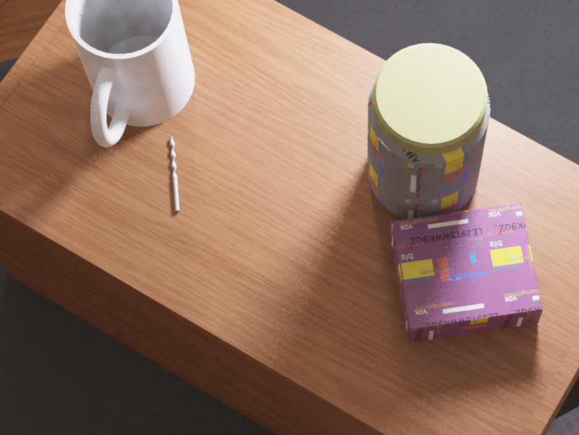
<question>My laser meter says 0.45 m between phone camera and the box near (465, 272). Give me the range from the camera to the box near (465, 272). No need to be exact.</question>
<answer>0.45 m.</answer>
